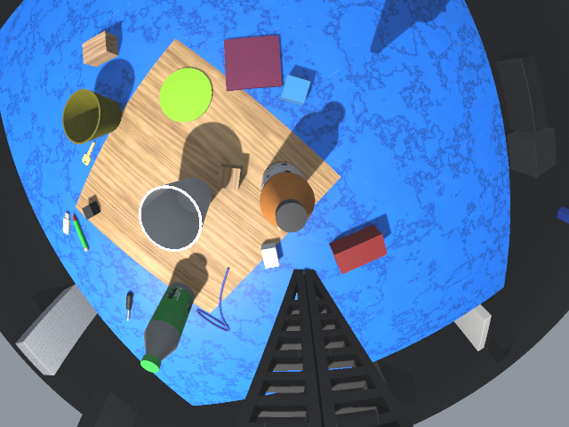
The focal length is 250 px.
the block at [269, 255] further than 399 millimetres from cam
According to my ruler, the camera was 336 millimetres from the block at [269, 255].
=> No
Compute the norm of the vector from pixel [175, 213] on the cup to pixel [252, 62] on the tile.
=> 209 millimetres
